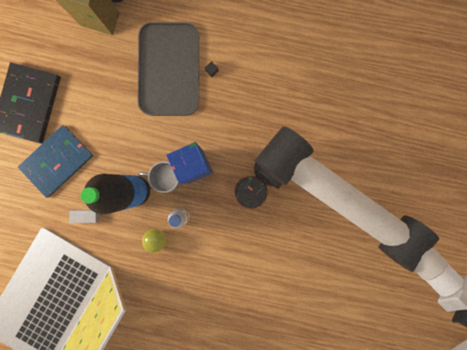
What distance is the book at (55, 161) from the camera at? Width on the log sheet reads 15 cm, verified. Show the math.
Actual span ≈ 15.0 cm (as stated)
Edge pixels: (40, 145), (69, 176)
Span in pixels = √((69 - 40)² + (176 - 145)²) = 42 px
Focal length ≈ 340 px
Depth = focal length · actual span / span in pixels = 340 · 15.0 / 42 = 121.4 cm
